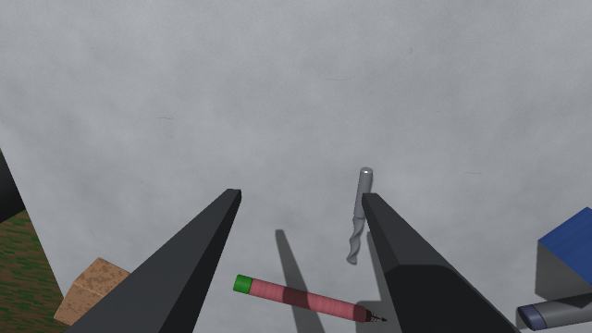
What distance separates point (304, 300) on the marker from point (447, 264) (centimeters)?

Roughly 15.4 centimeters.

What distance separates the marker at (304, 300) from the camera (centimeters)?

Roughly 19.7 centimeters.

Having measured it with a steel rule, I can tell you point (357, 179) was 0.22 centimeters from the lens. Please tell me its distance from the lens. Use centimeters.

I think there's been a mix-up: it looks like 15.6 centimeters, not 0.22 centimeters.

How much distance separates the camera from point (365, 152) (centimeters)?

Roughly 14.7 centimeters.

